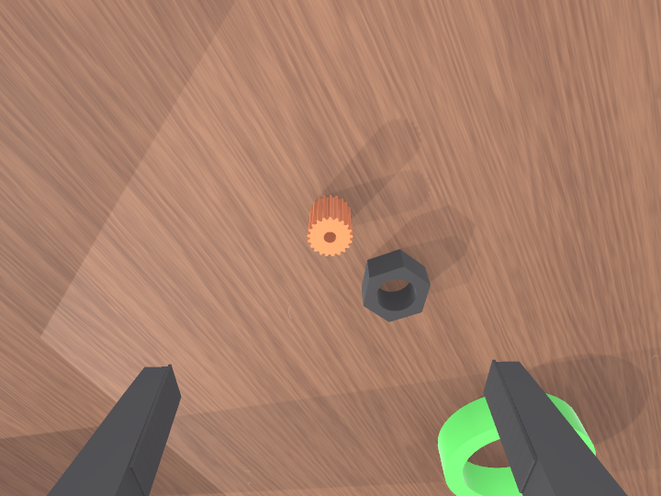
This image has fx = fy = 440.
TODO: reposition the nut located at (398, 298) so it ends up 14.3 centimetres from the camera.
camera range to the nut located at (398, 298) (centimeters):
24.3
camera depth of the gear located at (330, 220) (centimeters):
19.9
